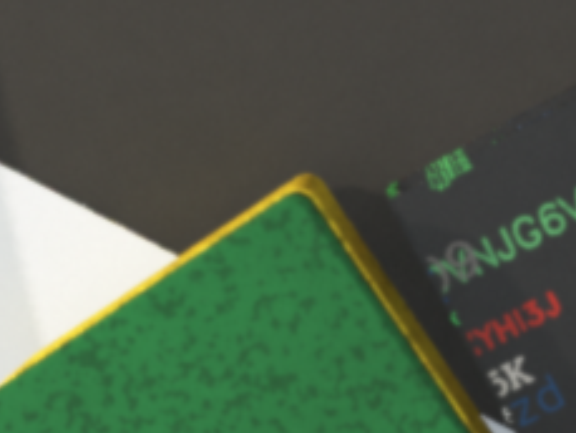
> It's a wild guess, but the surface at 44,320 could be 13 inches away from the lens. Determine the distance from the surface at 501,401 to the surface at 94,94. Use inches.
3.4
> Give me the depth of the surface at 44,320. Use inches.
7.6
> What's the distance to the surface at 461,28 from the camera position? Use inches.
7.1
